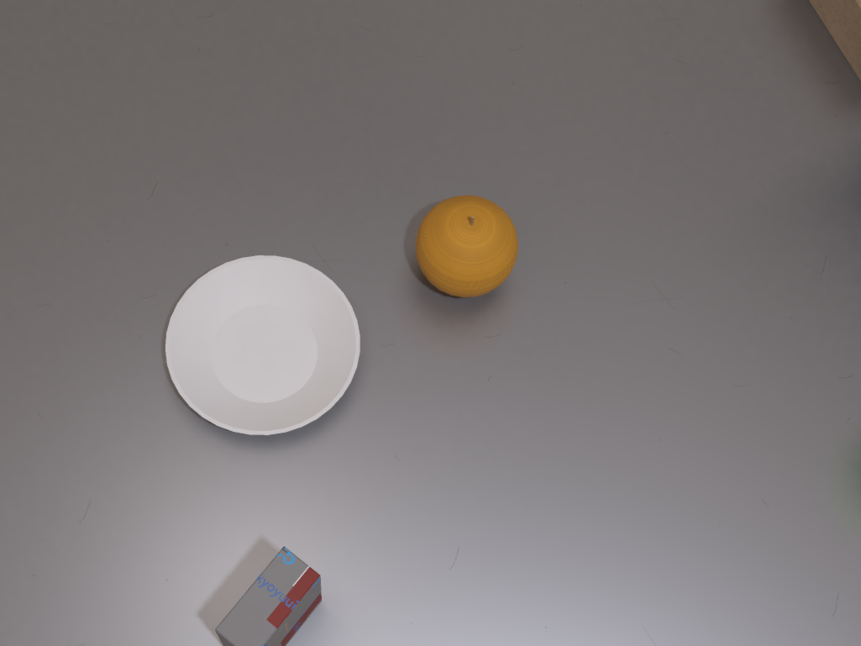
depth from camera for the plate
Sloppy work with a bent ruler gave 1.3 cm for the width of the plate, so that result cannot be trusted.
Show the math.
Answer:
Physical span: about 14.1 cm
Endpoints: (165, 345), (359, 345)
Apparent span = 359 - 165 = 194 px
Focal length: about 1220 px
Depth = focal length * physical span / apparent span = 1220 * 14.1 / 194 = 88.7 cm
